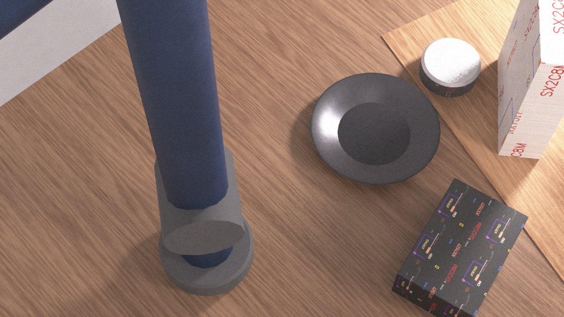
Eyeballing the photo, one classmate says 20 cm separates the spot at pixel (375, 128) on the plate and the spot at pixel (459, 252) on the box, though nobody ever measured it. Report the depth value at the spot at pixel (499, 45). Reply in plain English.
Depth: 132.1 cm.
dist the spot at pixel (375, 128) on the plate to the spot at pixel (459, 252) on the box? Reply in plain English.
The distance is about 23.4 cm.
